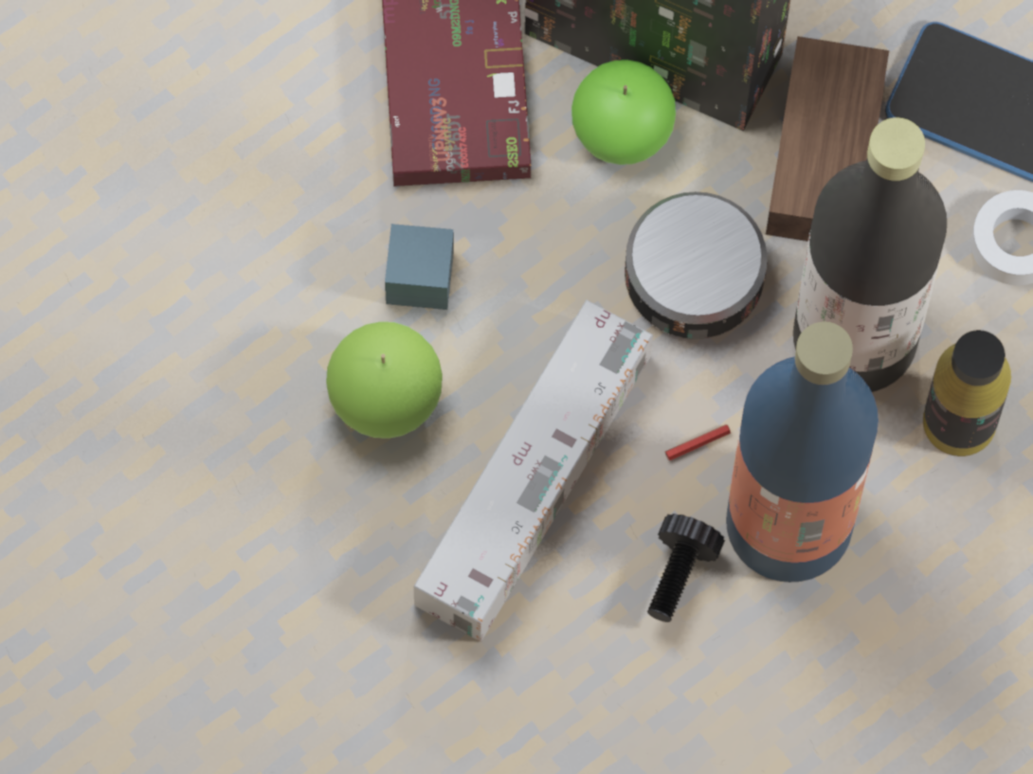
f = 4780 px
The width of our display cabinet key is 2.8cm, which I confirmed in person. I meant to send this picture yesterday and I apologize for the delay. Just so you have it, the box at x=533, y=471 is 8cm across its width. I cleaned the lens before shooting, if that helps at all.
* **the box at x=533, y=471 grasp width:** 8cm
